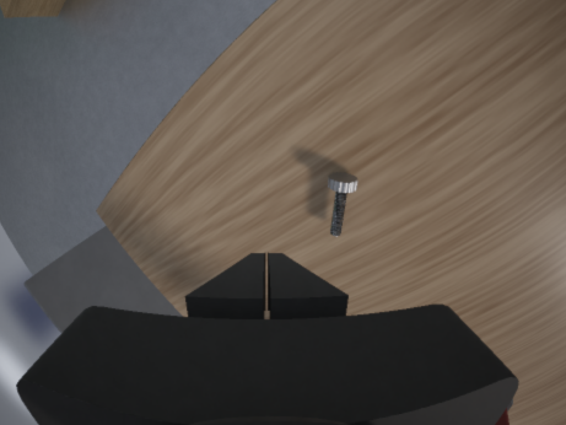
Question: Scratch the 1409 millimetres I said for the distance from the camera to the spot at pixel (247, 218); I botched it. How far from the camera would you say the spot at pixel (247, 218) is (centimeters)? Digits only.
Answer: 28.6

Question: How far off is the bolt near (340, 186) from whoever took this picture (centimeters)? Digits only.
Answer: 21.9

